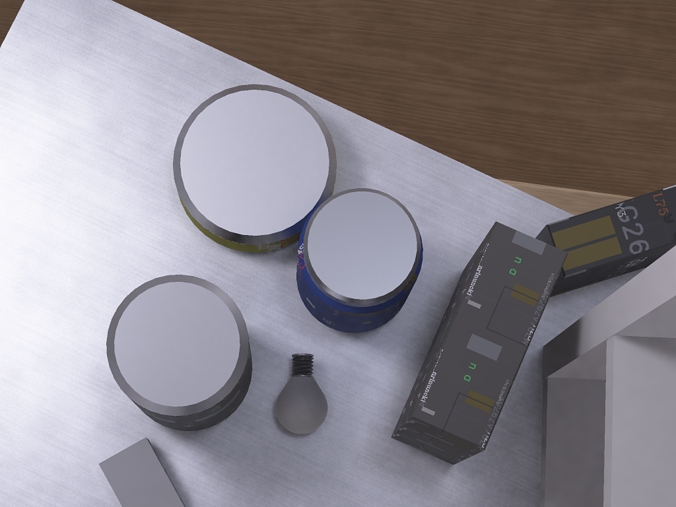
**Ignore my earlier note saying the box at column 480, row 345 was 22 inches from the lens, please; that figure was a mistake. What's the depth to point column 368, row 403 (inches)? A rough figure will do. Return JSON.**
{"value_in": 39}

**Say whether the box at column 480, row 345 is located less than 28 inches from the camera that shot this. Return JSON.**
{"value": false}

